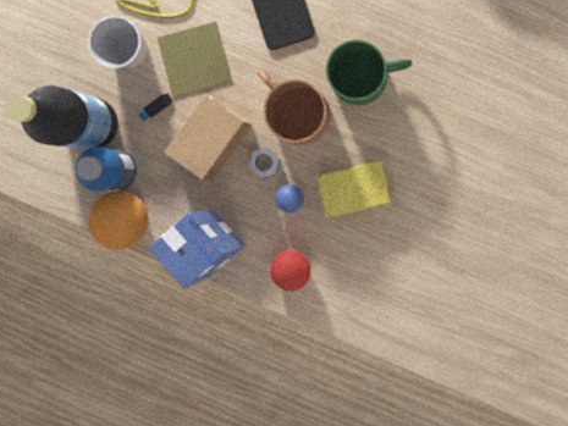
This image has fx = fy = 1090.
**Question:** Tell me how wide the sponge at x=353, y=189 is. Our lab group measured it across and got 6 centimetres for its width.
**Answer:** According to the information above, 6 centimetres.

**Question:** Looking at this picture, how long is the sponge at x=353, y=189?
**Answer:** It's 9 centimetres long.

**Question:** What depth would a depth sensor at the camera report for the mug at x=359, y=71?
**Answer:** 162 centimetres from the camera.

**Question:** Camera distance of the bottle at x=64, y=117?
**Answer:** 140 centimetres from the camera.

